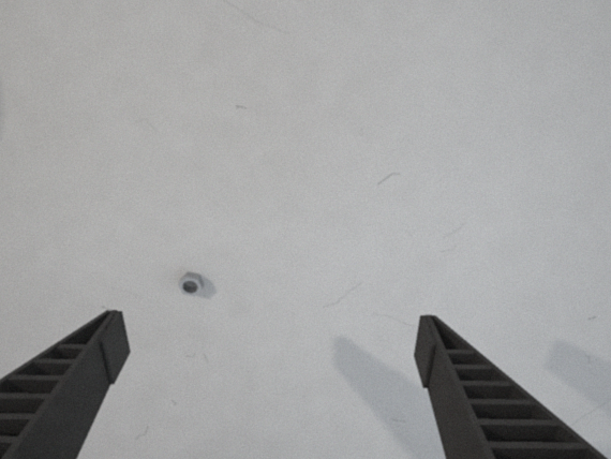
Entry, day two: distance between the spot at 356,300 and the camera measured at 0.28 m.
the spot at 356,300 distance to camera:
0.28 m
